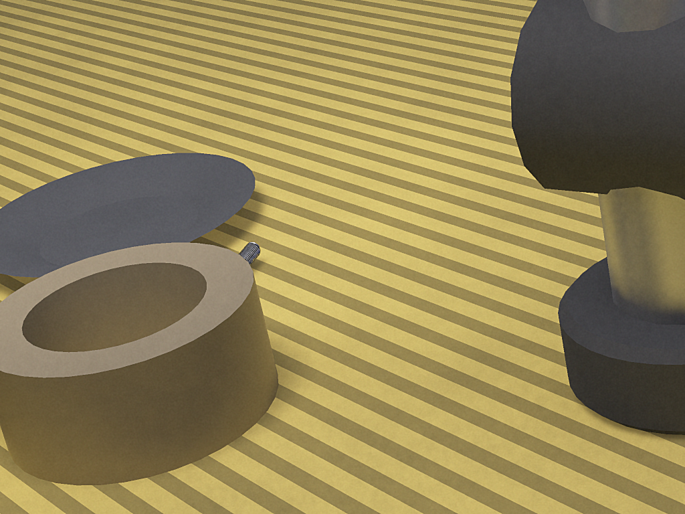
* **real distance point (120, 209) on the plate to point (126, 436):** 28 centimeters.
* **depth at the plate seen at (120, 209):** 89 centimeters.
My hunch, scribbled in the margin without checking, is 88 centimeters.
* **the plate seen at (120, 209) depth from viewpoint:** 89 centimeters.
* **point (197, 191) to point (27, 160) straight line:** 17 centimeters.
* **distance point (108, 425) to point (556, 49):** 22 centimeters.
